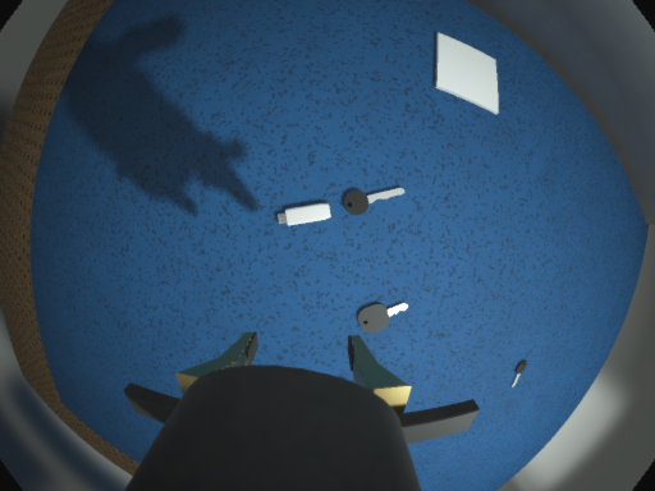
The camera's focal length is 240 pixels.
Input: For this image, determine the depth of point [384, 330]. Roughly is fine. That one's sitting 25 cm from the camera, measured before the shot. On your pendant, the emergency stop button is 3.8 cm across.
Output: 25 cm
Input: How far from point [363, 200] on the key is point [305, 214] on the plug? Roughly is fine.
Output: 6 cm
